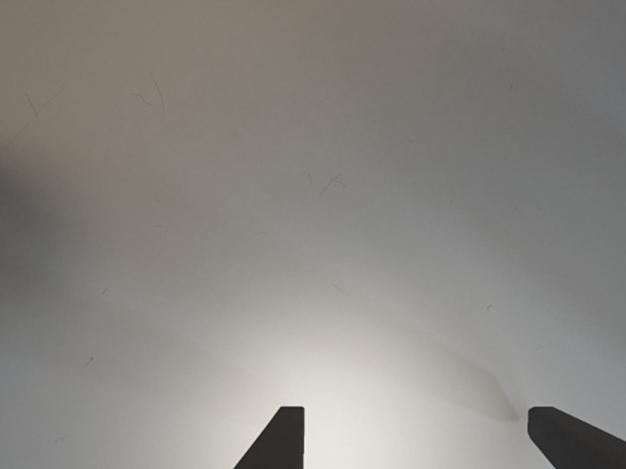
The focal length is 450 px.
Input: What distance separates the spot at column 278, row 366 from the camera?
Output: 12.7 cm
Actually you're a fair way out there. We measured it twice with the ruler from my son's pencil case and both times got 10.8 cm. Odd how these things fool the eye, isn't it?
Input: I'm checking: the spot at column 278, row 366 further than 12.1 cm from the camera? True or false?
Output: False
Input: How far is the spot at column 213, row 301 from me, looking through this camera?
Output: 11.4 cm
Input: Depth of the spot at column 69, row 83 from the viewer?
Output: 13.9 cm
